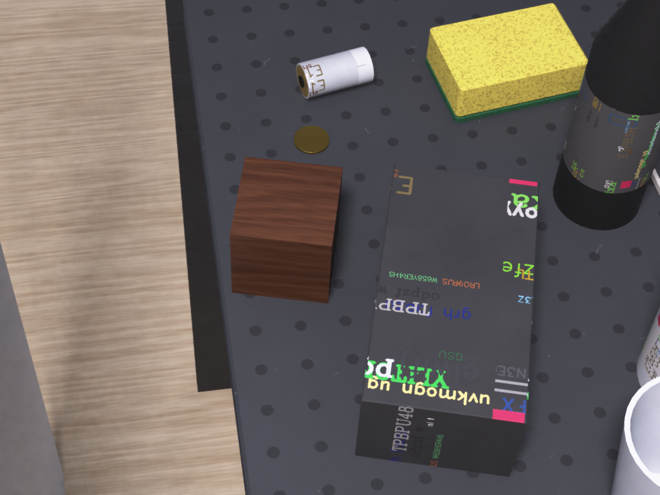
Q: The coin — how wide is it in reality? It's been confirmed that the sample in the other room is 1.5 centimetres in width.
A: about 2.5 centimetres
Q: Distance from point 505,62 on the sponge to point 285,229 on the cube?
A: about 22.8 centimetres
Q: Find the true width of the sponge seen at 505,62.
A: about 7.1 centimetres
